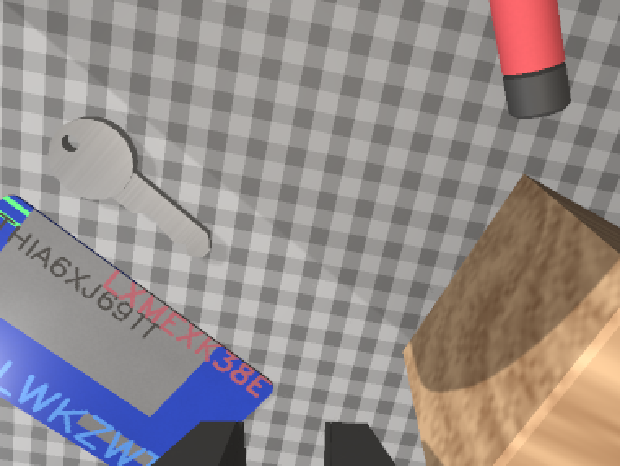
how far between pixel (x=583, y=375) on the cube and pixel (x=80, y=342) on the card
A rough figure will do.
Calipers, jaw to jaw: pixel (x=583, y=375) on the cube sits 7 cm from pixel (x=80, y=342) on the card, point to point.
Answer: 7 cm
